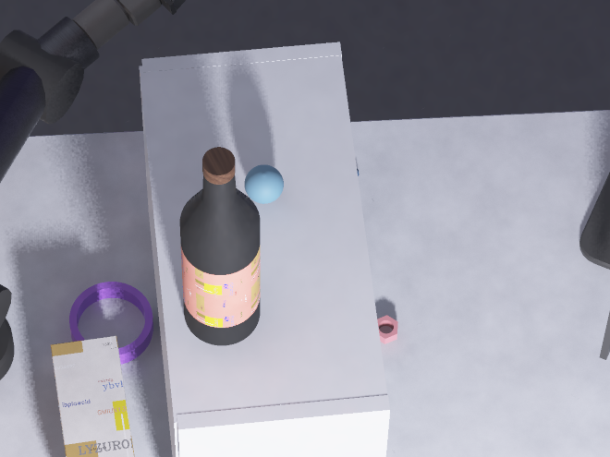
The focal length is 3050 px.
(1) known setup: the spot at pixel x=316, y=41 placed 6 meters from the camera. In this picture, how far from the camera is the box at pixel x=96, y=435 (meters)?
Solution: 4.41 meters
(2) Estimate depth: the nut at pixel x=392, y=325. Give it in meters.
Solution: 4.6 meters
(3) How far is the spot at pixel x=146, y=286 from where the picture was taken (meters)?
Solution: 4.64 meters
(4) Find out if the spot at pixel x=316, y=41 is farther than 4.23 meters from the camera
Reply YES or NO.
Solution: YES
